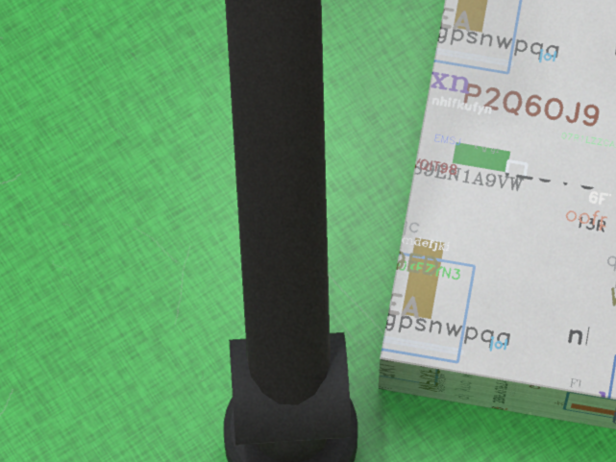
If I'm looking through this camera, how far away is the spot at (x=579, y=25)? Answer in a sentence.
Measured from the camera, the spot at (x=579, y=25) is 194 centimeters away.
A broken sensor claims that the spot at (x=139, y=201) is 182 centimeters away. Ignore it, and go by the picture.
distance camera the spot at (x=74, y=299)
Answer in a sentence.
The depth of the spot at (x=74, y=299) is 194 centimeters.
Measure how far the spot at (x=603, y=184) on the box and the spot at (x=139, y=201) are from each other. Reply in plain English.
Straight-line distance, the spot at (x=603, y=184) on the box to the spot at (x=139, y=201): 26 centimeters.
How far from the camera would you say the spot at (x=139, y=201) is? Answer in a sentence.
The spot at (x=139, y=201) has a depth from the camera of 196 centimeters.
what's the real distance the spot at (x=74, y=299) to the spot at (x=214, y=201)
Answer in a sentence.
In the real scene, the spot at (x=74, y=299) and the spot at (x=214, y=201) are separated by 10 centimeters, point to point.
